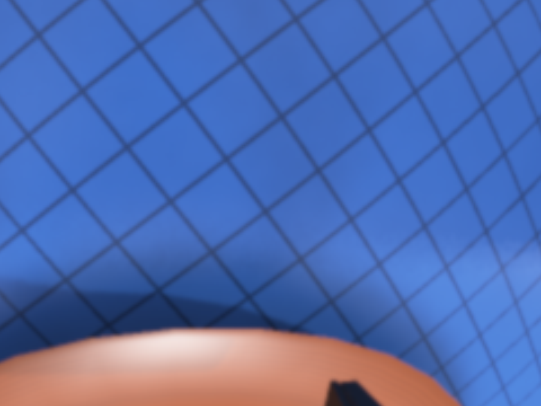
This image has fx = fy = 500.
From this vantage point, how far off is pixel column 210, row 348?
around 0.136 meters

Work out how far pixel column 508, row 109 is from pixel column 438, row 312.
around 0.075 meters

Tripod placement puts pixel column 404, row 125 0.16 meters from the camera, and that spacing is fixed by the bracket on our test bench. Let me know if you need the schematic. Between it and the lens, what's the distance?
0.16 meters

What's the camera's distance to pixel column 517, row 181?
around 0.179 meters

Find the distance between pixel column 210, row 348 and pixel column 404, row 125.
around 0.093 meters

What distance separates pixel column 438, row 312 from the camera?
around 0.185 meters

